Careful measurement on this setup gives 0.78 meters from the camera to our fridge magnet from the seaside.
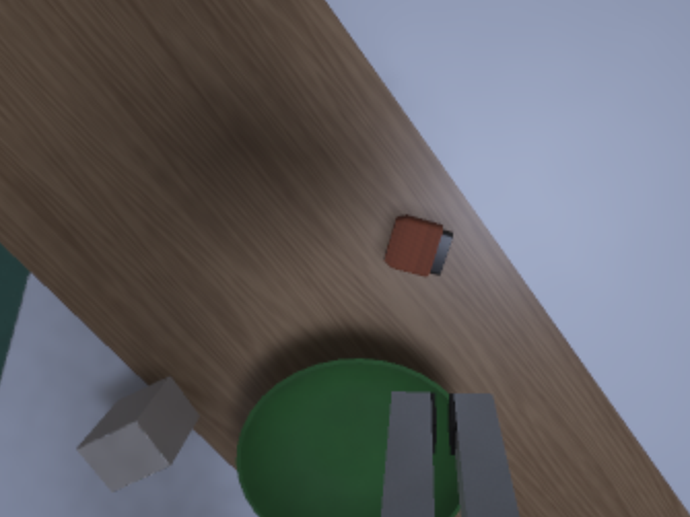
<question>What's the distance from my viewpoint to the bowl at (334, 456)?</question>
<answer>0.391 meters</answer>
